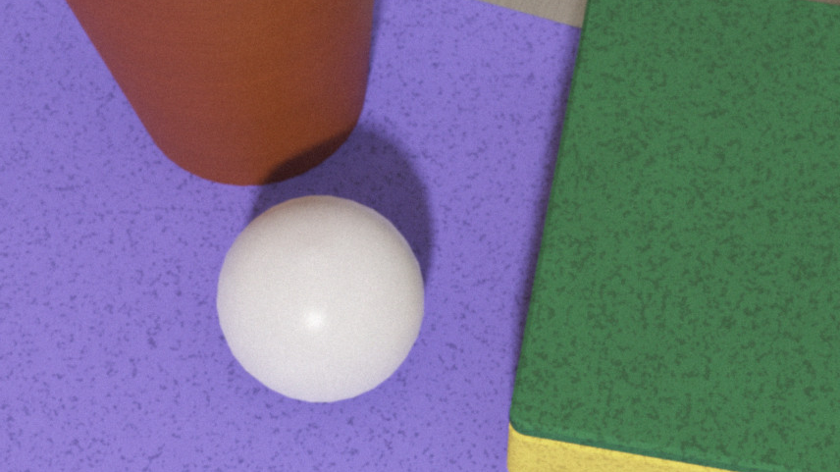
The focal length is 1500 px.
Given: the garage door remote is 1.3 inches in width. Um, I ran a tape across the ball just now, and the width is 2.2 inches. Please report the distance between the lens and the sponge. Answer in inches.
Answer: 16.1 inches
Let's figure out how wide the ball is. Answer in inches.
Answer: 2.2 inches
